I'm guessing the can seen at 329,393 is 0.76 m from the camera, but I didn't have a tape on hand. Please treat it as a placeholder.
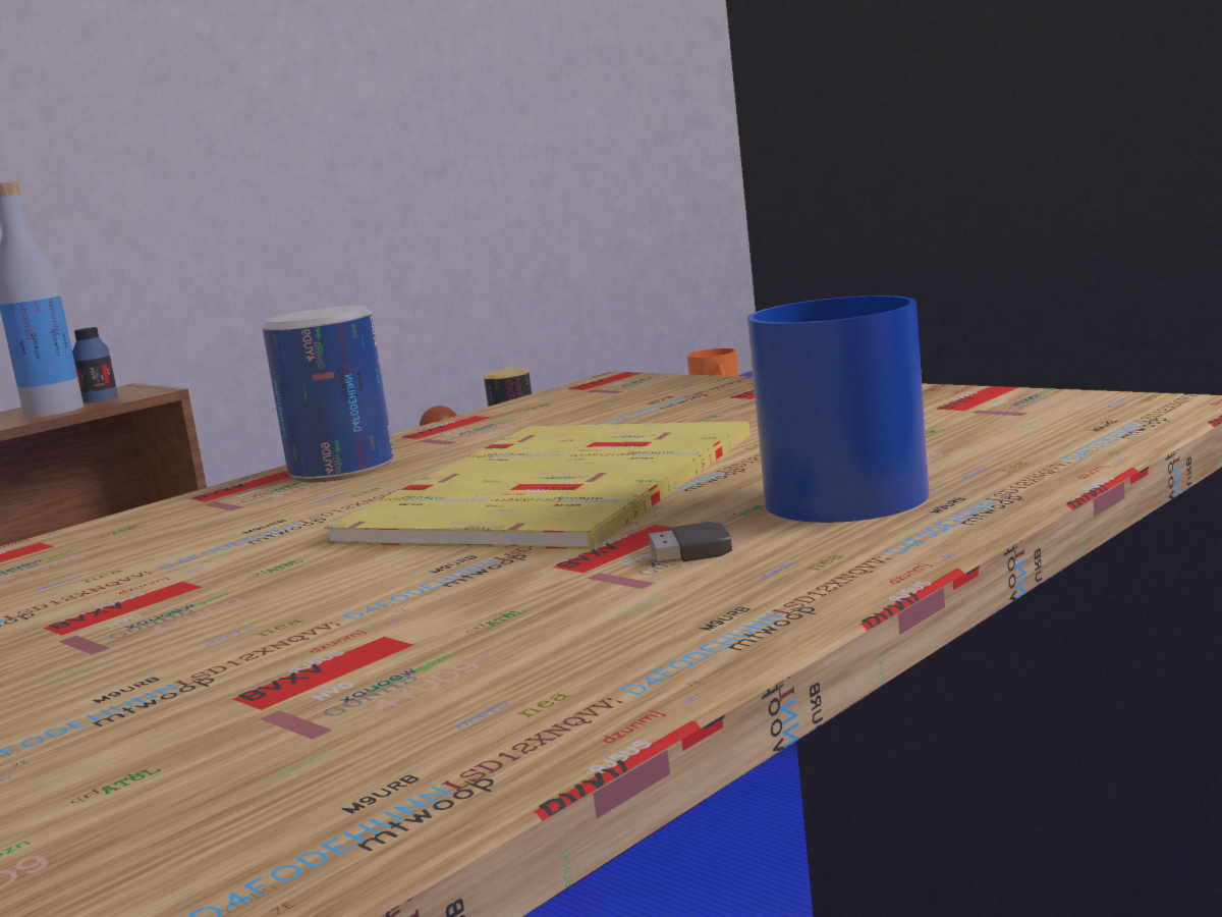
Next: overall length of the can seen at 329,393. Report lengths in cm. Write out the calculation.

Depth: about 91.0 cm
Edge pixels: (315, 309), (343, 478)
Size in pixels = sqrt((343 - 315)^2 + (478 - 309)^2) = 171 px
Focal length: about 1360 px
True size = depth * size in pixels / focal length = 91.0 * 171 / 1360 = 11.4 cm
